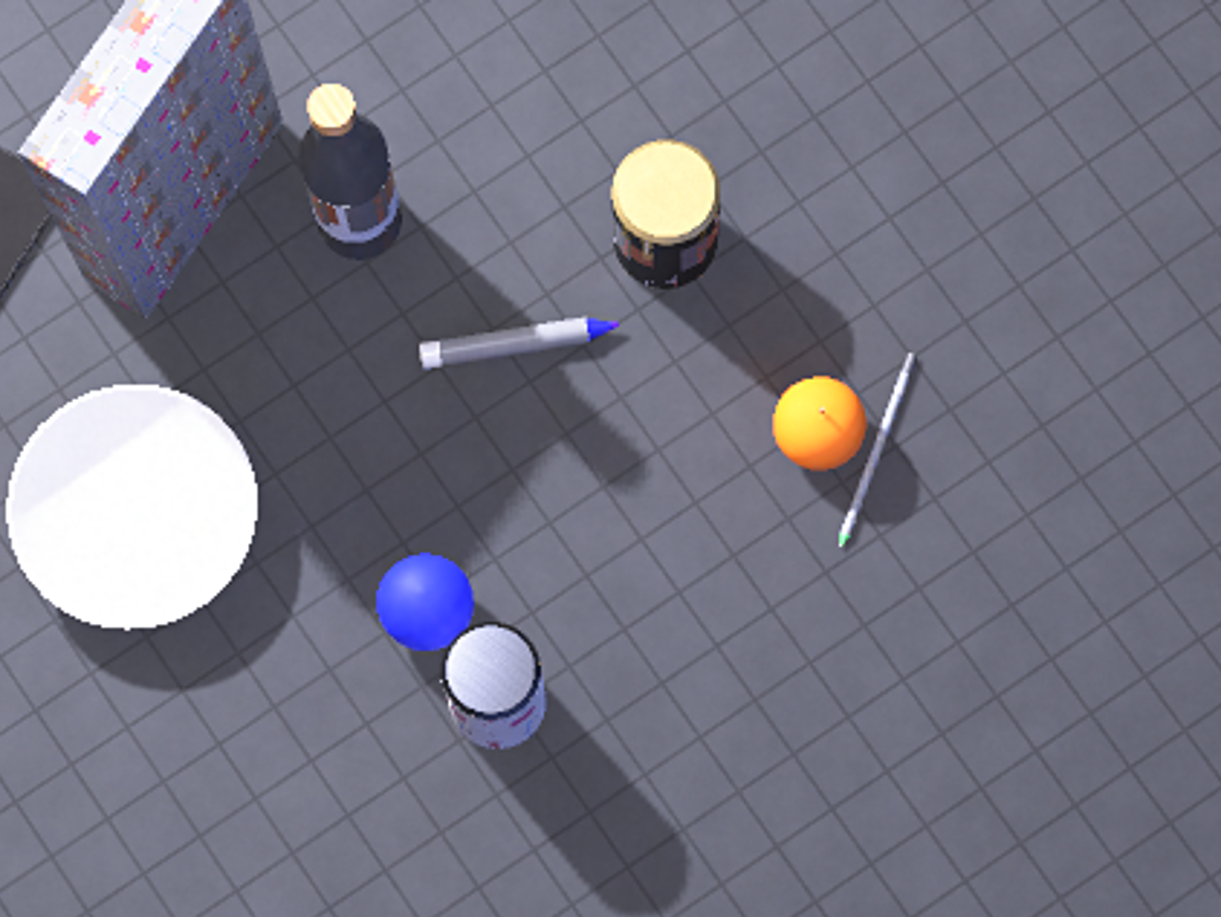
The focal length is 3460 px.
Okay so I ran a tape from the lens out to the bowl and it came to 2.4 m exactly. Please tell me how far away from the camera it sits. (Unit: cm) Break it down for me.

Depth = 240.0 cm (from the question)
There's nothing to calculate: the depth is 240.0 cm.
